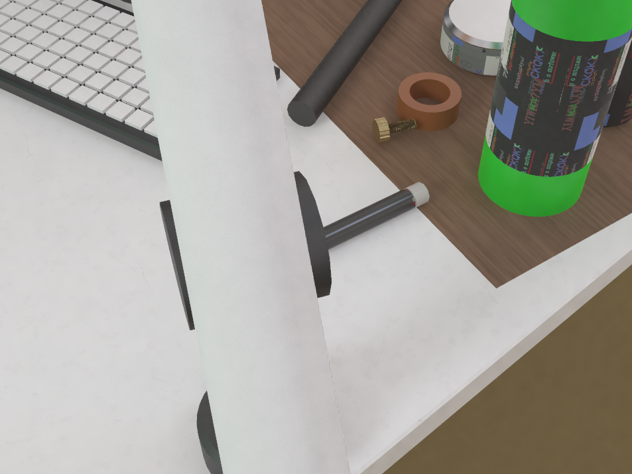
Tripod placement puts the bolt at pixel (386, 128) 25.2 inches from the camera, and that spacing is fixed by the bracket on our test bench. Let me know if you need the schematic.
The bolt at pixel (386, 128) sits 25.2 inches from the camera.
